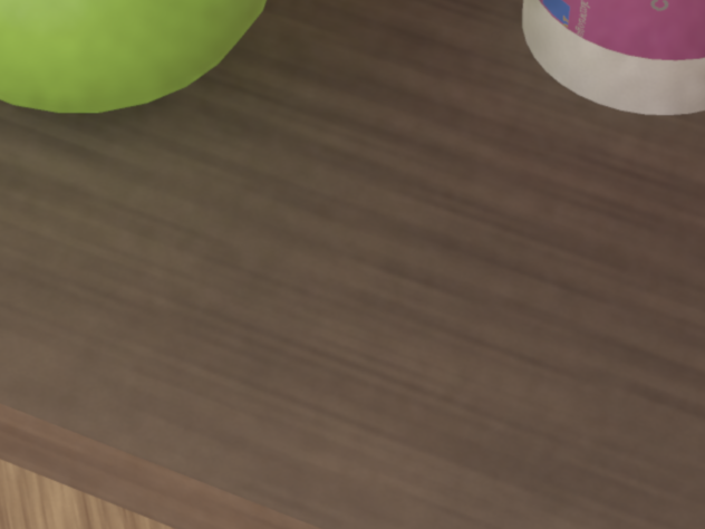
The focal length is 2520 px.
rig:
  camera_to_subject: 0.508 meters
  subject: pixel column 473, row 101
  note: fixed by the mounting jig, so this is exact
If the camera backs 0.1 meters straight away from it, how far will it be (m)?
0.608 meters.
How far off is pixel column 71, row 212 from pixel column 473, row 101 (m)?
0.085 meters.
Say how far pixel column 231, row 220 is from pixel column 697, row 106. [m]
0.098 meters.
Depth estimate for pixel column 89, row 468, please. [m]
0.454 meters.
